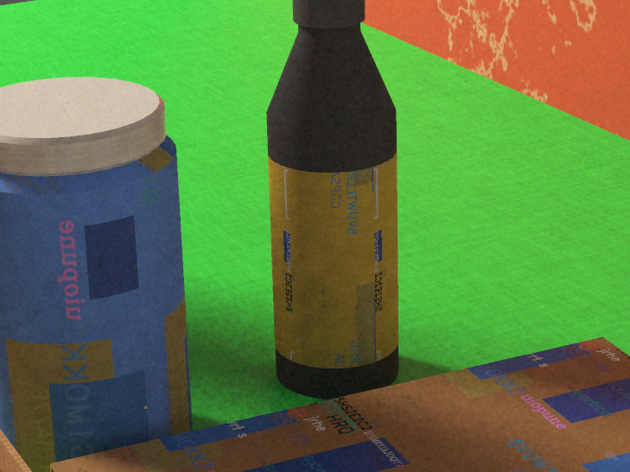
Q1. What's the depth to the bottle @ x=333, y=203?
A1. 28.3 inches

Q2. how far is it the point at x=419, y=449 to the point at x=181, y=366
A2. 4.1 inches

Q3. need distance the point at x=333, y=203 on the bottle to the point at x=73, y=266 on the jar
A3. 4.9 inches

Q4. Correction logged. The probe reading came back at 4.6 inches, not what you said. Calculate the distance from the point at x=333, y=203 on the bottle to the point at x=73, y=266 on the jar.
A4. 4.6 inches

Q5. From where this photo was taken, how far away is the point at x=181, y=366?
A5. 25.4 inches

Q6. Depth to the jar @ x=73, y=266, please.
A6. 23.6 inches

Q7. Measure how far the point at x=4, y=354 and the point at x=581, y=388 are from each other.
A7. 8.4 inches

